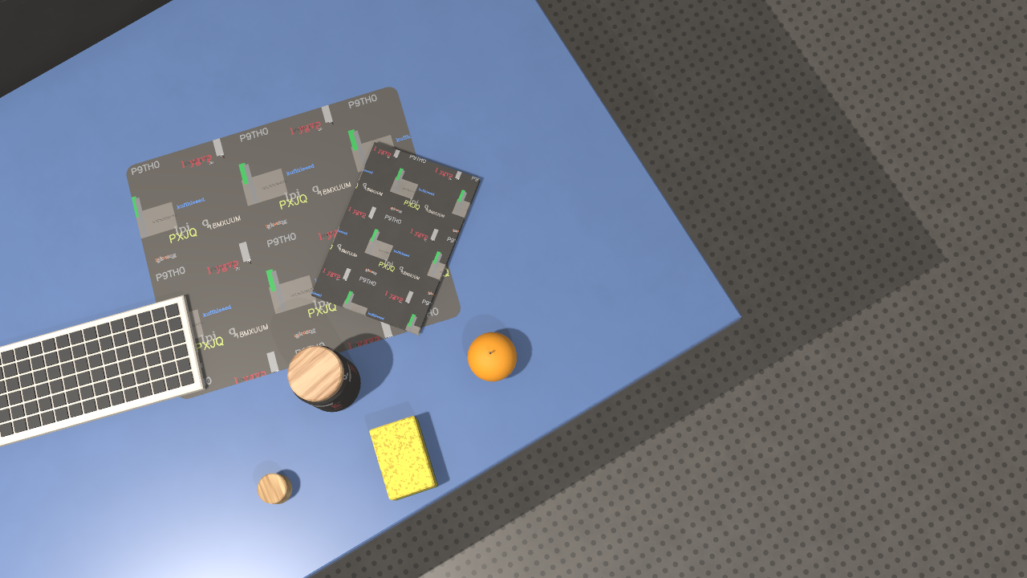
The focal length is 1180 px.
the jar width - 0.07 m.
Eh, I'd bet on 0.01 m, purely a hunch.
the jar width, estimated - 0.07 m.
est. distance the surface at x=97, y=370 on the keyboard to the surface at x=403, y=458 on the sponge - 0.43 m.
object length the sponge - 0.09 m.
